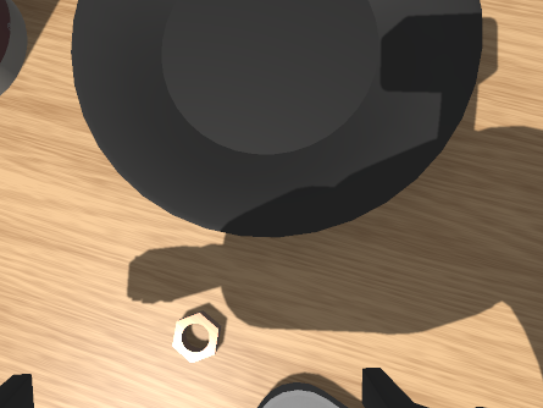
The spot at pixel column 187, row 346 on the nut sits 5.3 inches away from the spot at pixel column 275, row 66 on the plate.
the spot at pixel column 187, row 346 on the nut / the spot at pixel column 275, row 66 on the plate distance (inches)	5.3
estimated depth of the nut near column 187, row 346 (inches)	7.9
